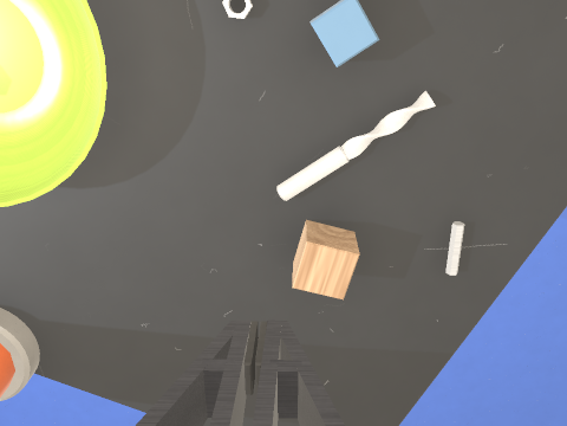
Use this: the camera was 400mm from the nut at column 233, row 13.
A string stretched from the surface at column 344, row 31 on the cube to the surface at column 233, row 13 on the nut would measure 92mm.
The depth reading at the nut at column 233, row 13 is 400mm.
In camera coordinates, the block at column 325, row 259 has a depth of 442mm.
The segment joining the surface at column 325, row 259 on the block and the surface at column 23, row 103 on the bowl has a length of 295mm.
